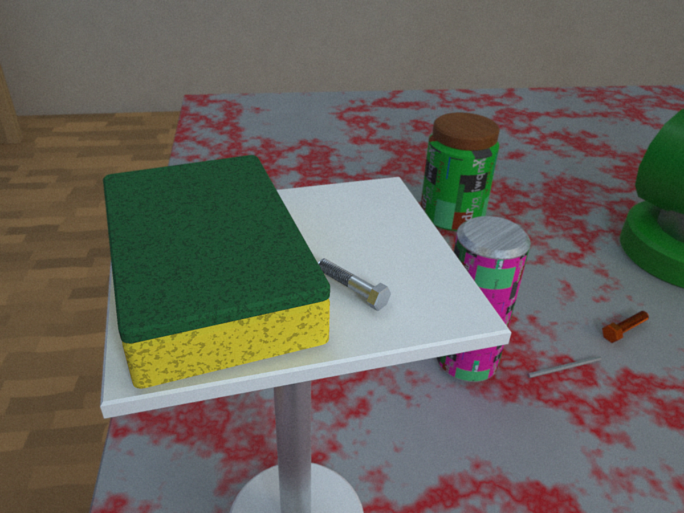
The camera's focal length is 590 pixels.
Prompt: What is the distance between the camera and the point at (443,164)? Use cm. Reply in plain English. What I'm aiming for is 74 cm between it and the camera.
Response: Depth: 62.7 cm.

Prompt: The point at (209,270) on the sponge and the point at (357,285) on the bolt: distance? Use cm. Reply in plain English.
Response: Roughly 6 cm.

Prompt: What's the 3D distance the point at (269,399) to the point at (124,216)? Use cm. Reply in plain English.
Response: 27.1 cm

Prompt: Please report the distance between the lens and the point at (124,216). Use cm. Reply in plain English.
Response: Looks like 23.2 cm.

